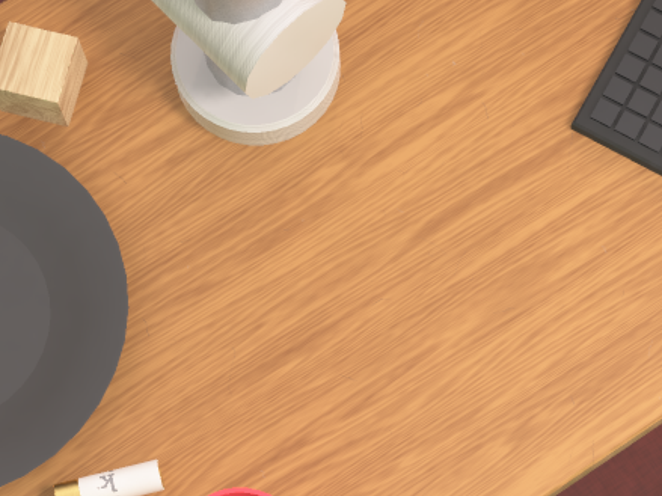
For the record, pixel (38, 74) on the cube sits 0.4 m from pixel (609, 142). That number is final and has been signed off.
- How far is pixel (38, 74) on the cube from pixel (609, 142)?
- Straight line: 0.4 m.
